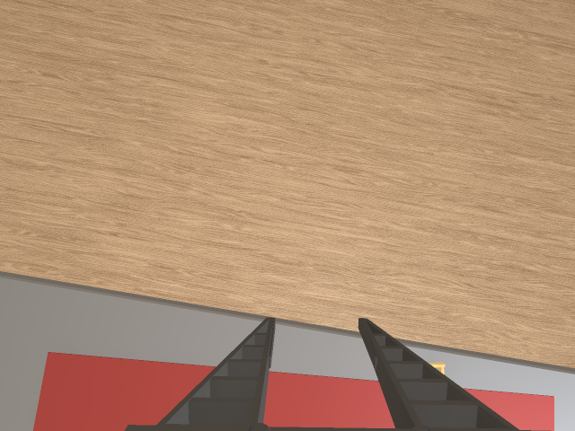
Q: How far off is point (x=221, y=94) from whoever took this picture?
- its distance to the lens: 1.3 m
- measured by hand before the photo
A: 1.3 m.
